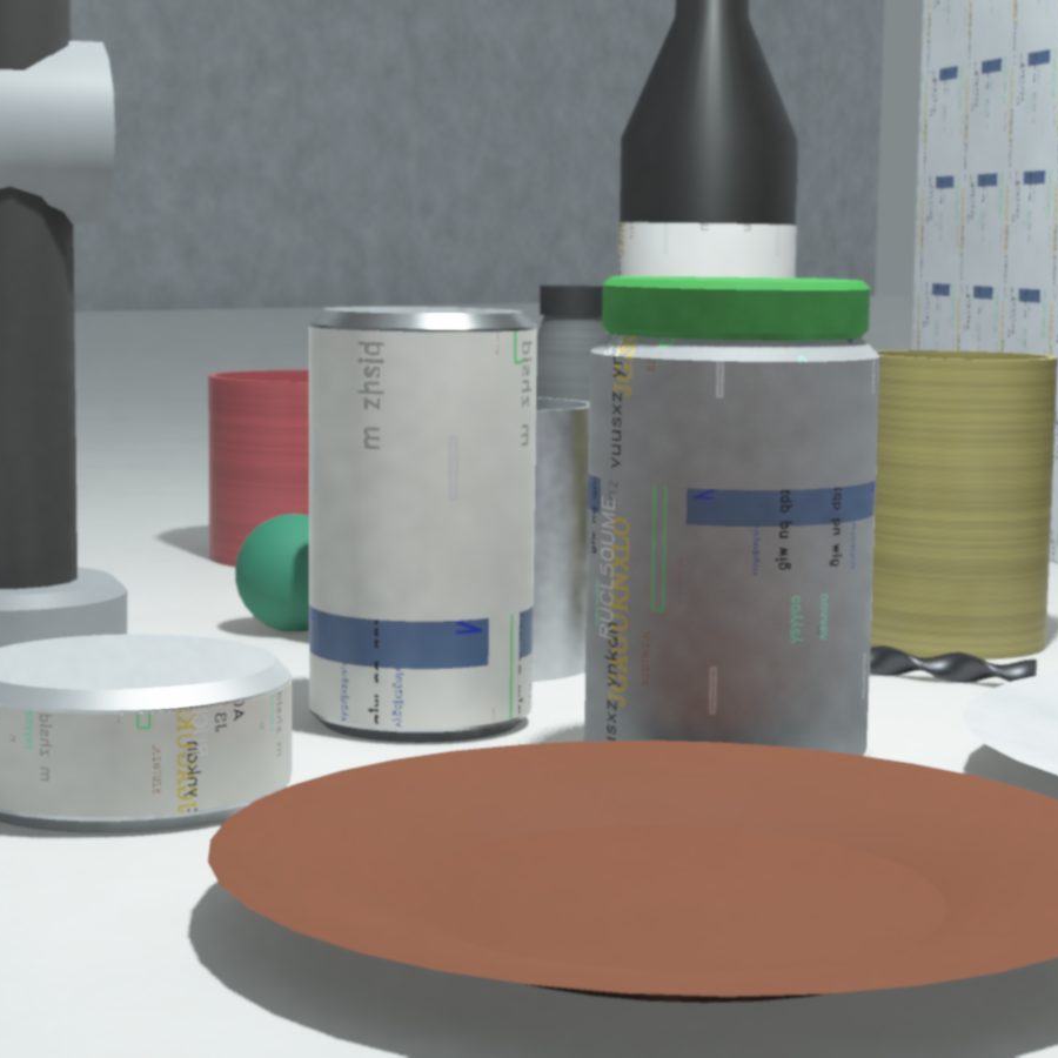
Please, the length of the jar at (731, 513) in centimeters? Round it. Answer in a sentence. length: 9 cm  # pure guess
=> The overall length of the jar at (731, 513) works out to 12 cm.
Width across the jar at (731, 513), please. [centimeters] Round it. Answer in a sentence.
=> Width-wise, the jar at (731, 513) comes in at 8 cm.
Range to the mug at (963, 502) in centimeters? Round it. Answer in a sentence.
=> Measured from the camera, the mug at (963, 502) is 79 cm away.
